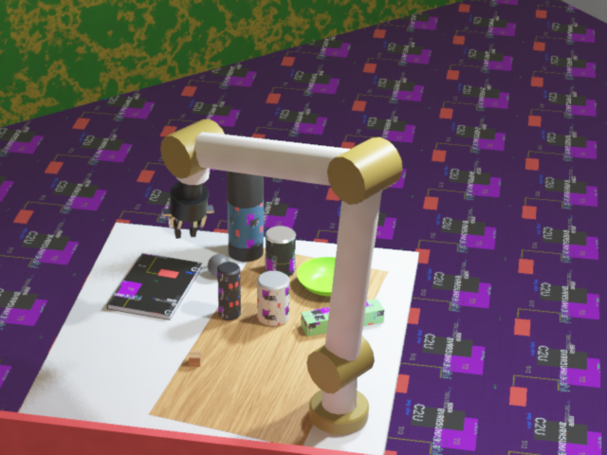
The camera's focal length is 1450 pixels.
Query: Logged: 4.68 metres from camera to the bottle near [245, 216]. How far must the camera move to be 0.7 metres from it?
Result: 3.98 metres
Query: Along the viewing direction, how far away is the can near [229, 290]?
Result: 4.43 metres
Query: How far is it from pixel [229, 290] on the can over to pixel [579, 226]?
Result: 3.18 metres
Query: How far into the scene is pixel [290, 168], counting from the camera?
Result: 3.75 metres
